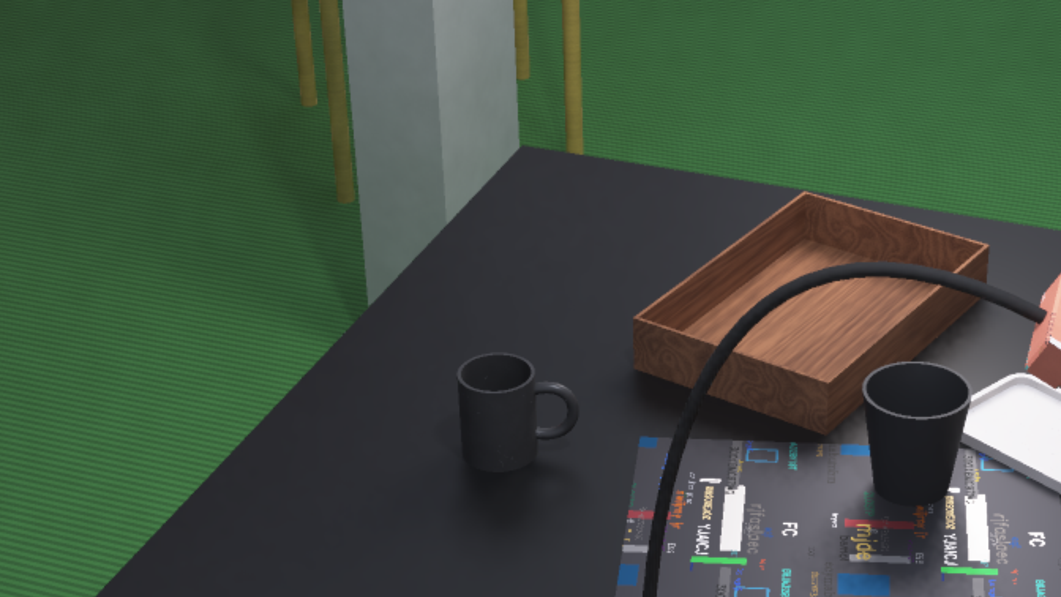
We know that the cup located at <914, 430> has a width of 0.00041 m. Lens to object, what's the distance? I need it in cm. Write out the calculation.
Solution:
0.00041 m can't be right, so I'll go by the picture.
Physical size ≈ 7.4 cm
Edge pixels: (869, 434), (960, 434)
Apparent size = 960 - 869 = 91 px
Focal length ≈ 2340 px
Distance from the camera = focal length × physical size / apparent size = 2340 × 7.4 / 91 = 190.3 cm
